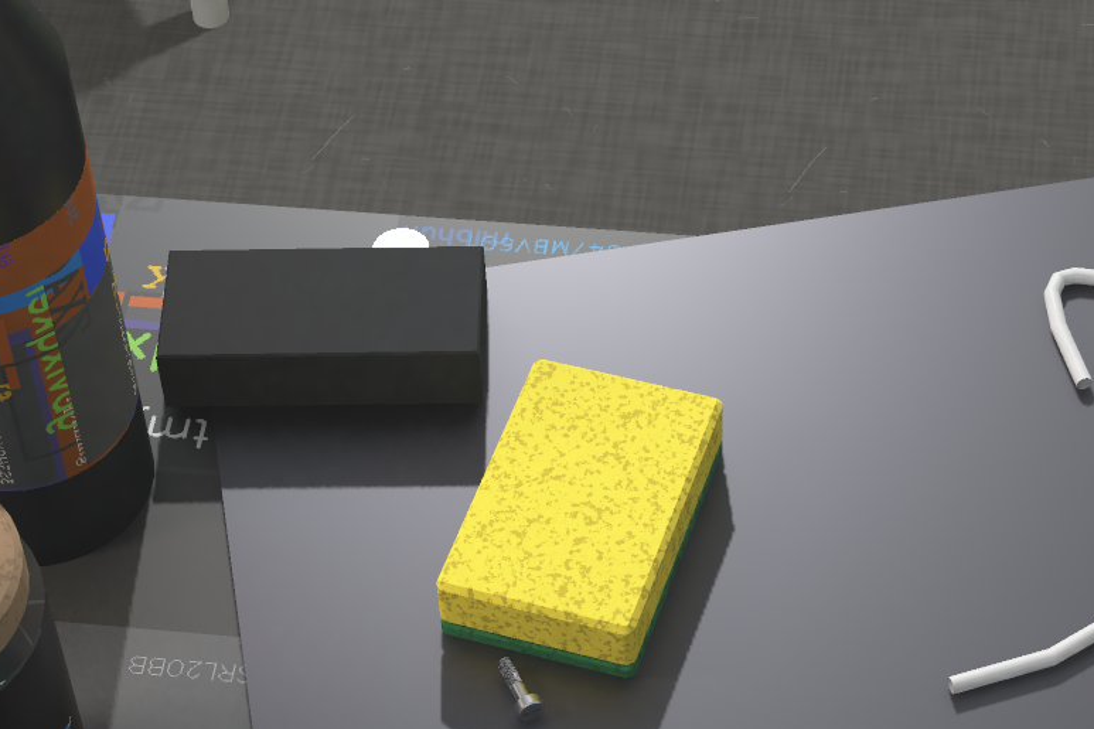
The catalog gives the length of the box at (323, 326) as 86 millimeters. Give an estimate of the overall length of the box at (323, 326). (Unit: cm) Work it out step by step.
Physical size ≈ 8.6 cm (from the question)
So the length is 8.6 cm.
